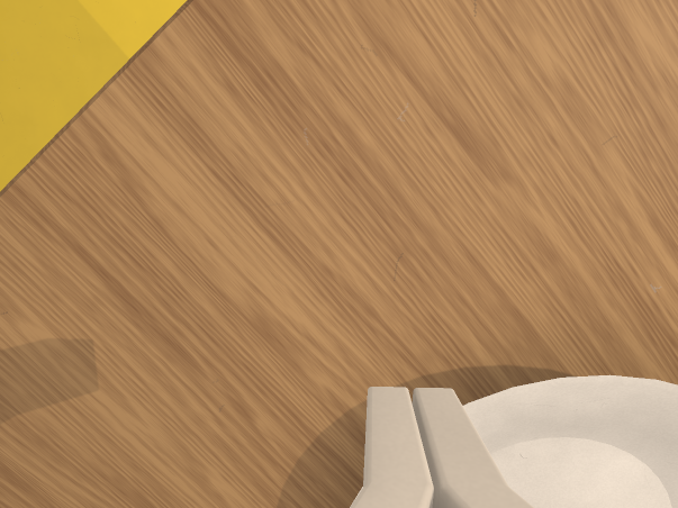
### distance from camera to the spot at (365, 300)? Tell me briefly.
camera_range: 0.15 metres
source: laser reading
The depth is 0.15 metres.

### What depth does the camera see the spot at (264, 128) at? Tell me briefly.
0.134 metres.

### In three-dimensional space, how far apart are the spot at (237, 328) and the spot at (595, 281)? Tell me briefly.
It comes to 0.116 metres.

